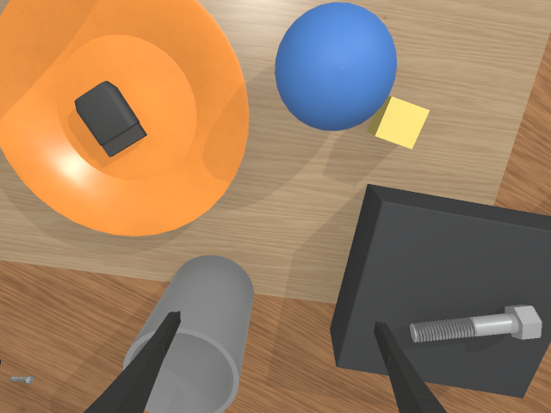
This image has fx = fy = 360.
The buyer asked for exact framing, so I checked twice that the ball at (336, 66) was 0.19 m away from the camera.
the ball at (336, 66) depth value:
0.19 m
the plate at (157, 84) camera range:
0.263 m
